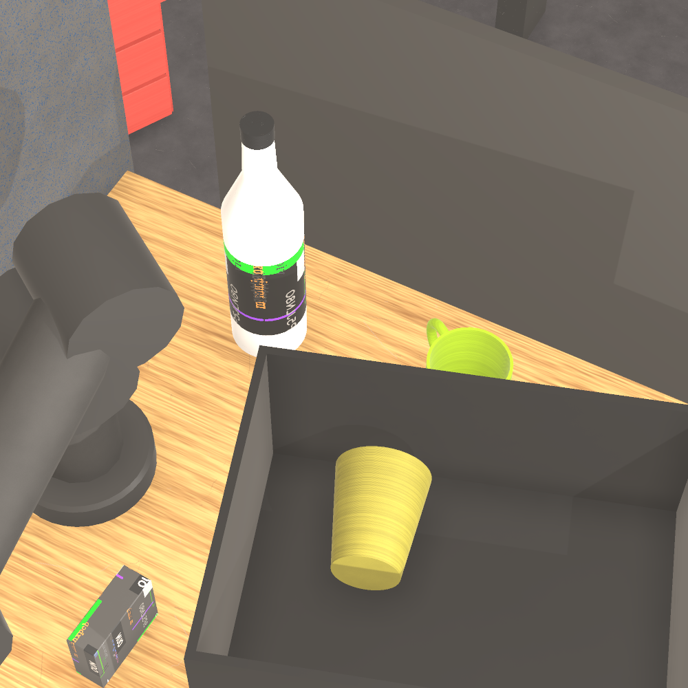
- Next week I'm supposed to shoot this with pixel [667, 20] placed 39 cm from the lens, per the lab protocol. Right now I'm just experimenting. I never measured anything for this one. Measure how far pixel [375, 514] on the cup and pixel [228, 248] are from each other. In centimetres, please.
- Around 29 cm.
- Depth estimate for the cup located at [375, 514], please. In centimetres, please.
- Around 142 cm.
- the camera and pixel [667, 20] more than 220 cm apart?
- Yes.
